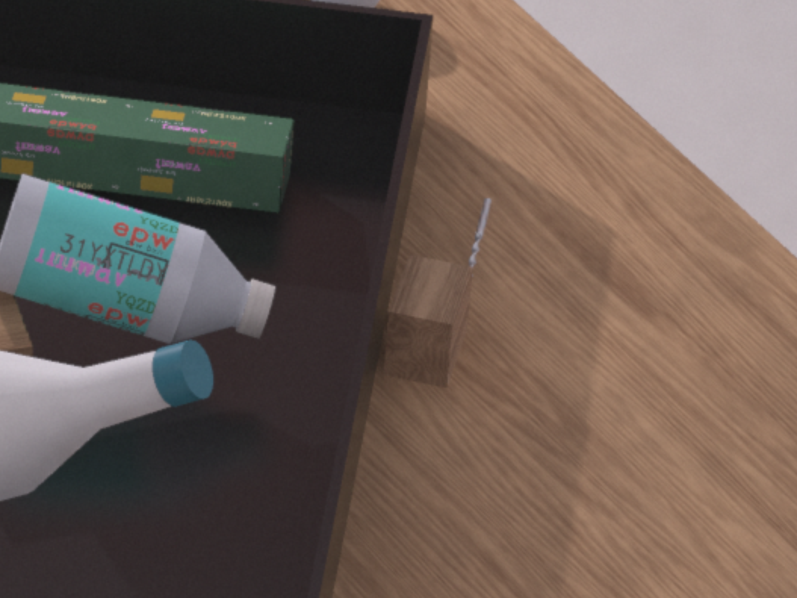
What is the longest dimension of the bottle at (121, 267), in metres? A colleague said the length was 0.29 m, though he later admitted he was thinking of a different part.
It's 0.15 m long.

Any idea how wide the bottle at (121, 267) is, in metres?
Close to 0.06 m.

